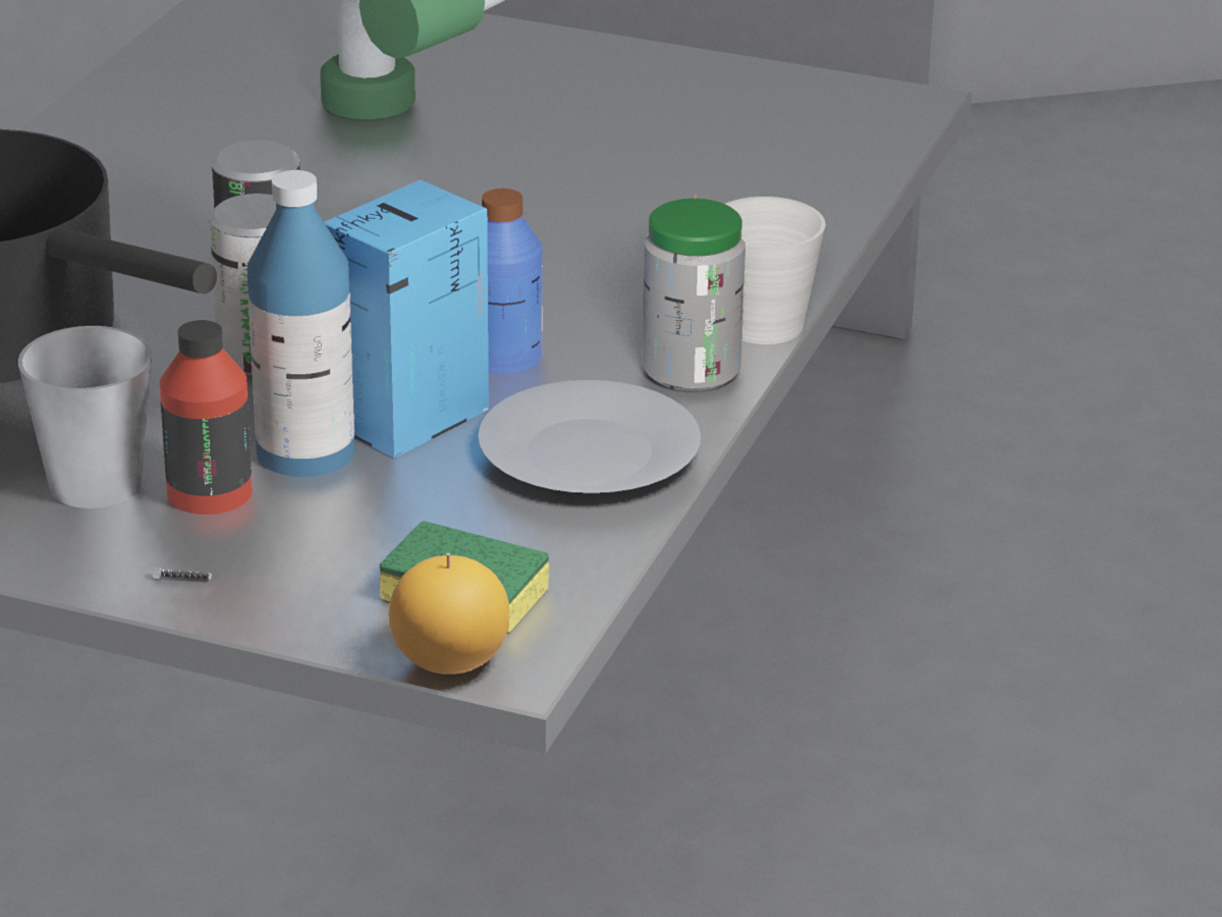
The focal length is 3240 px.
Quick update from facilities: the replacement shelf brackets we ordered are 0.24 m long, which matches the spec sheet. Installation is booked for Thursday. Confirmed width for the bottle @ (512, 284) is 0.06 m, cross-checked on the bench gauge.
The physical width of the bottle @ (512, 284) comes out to 0.06 m.
